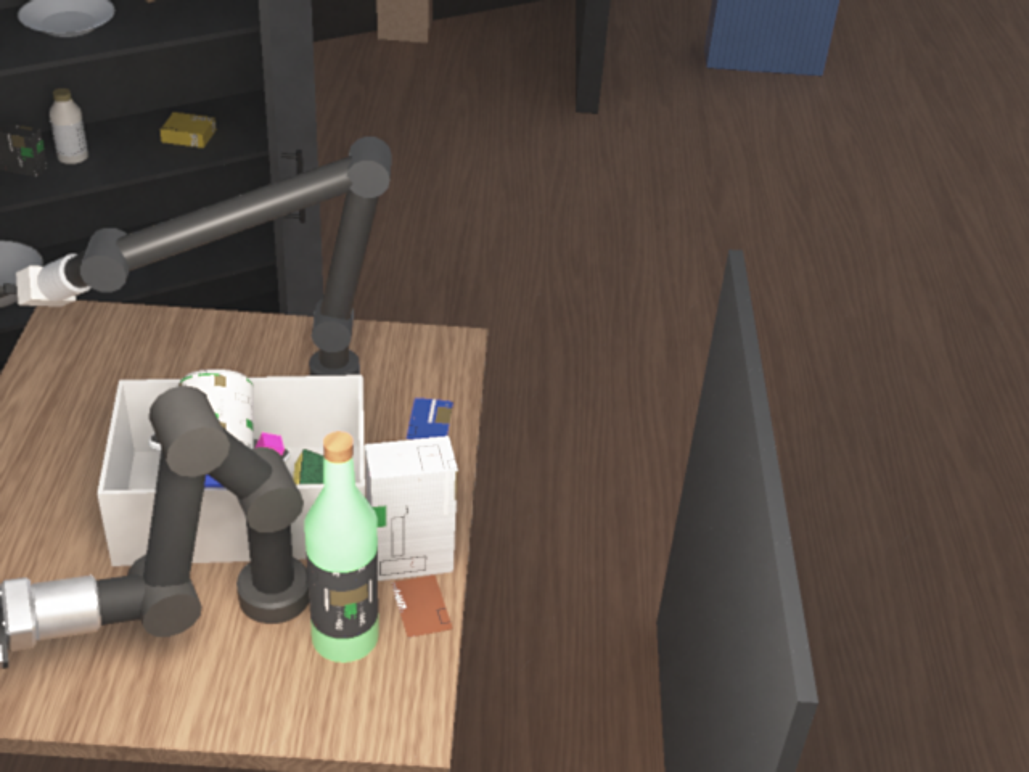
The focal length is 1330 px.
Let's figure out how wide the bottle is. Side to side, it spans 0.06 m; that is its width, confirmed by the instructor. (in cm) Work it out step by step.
Physical size = 6.0 cm (from the question)
So the width is 6.0 cm.
